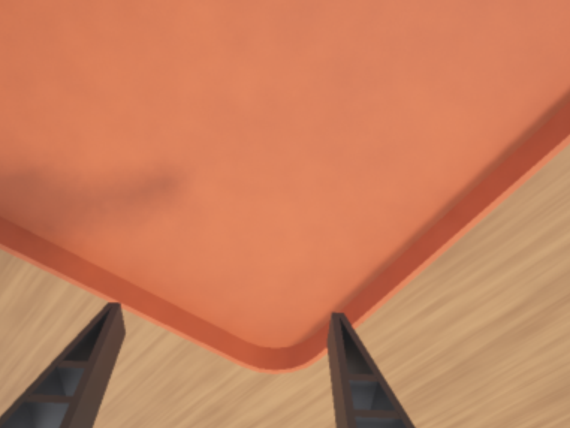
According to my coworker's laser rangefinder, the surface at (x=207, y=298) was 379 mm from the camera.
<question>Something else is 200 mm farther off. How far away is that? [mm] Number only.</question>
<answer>579</answer>
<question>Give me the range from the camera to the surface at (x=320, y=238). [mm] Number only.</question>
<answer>350</answer>
